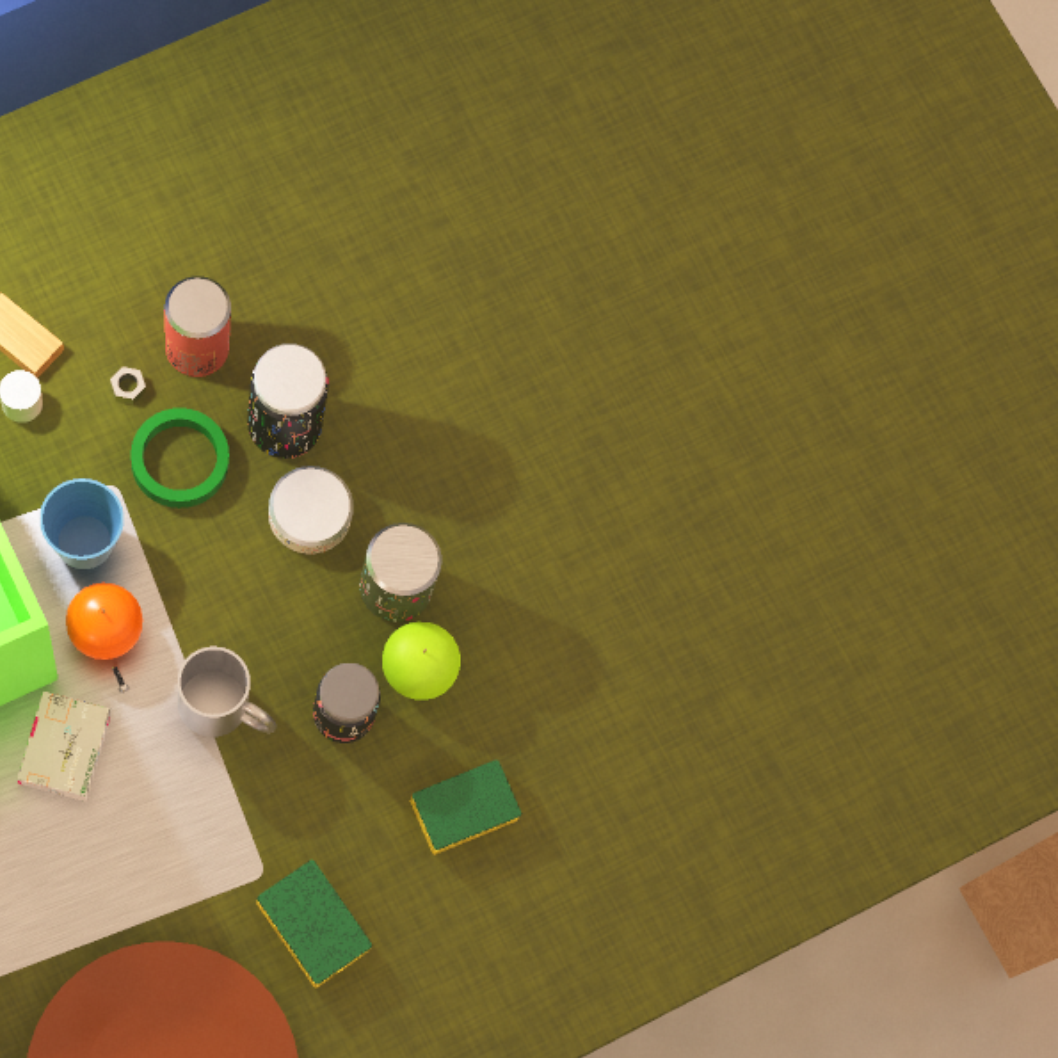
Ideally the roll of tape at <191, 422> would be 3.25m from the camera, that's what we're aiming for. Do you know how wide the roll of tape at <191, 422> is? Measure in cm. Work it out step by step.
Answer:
Distance from the camera ≈ 274.9 cm
Endpoints: (132, 457), (228, 457)
Span in the image = 228 - 132 = 96 px
Focal length ≈ 2710 px
Real span = distance from the camera × span in the image / focal length = 274.9 × 96 / 2710 = 9.7 cm
